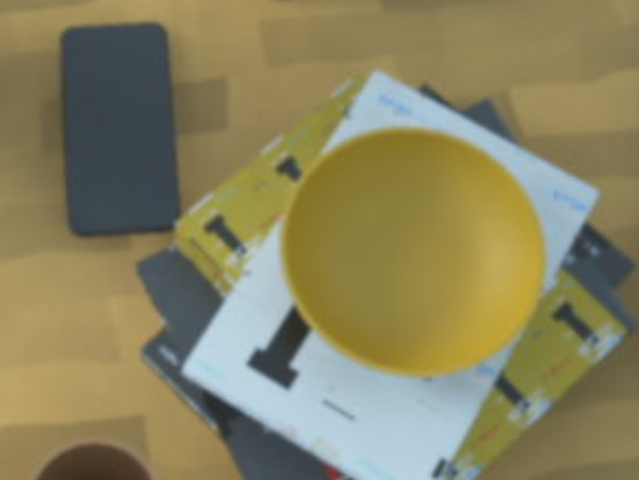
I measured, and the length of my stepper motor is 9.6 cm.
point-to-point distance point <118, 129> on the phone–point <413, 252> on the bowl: 20.8 cm
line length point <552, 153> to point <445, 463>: 24.2 cm
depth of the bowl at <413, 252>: 74.9 cm
